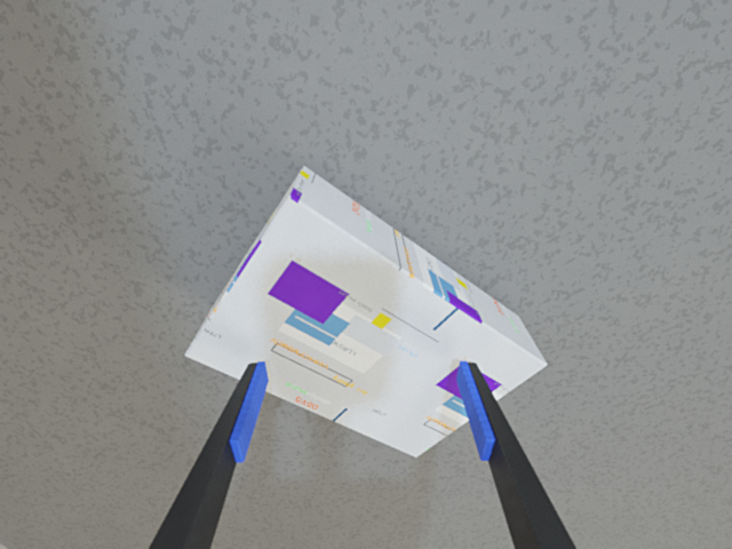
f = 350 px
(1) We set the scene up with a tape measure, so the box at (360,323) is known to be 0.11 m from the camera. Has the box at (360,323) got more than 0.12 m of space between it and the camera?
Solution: no
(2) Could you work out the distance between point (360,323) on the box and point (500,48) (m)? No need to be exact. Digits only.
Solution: 0.09
